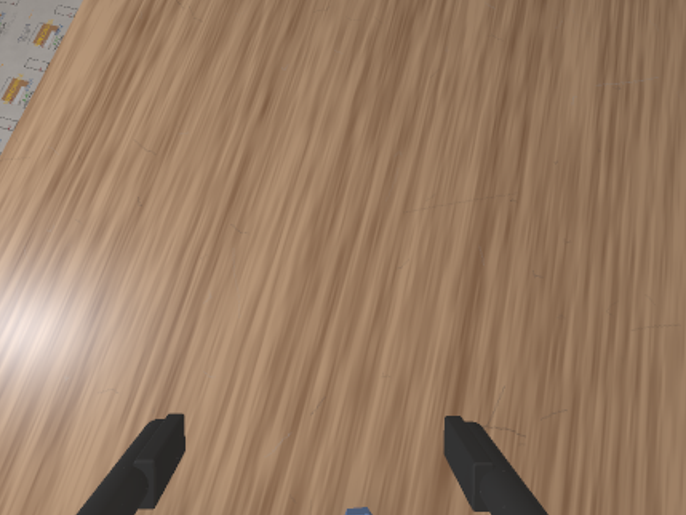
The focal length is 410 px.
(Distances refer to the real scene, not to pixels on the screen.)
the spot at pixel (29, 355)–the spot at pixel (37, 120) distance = 139 mm.
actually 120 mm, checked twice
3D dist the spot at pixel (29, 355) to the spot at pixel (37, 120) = 120 mm.
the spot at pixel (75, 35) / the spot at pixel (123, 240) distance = 127 mm.
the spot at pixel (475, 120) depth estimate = 204 mm.
